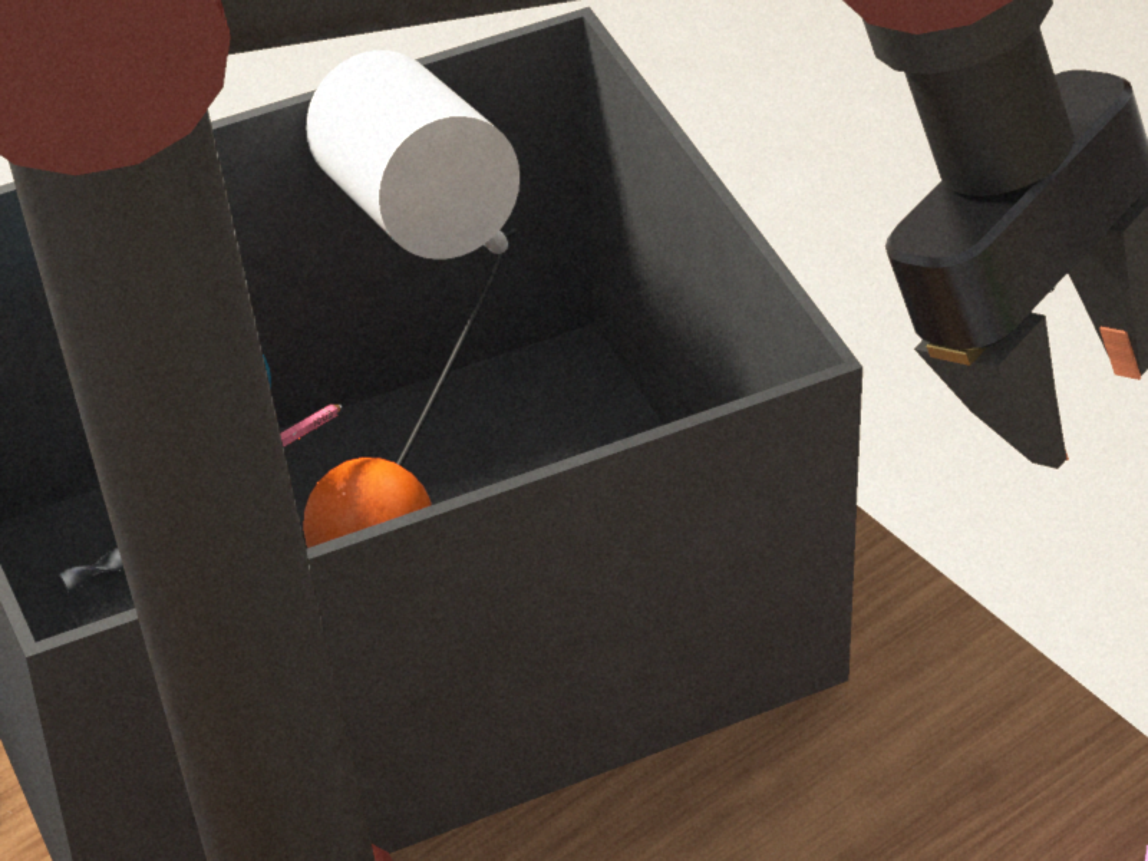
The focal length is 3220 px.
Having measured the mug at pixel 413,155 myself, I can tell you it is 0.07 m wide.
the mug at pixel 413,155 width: 0.07 m.
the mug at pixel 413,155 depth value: 1.51 m.
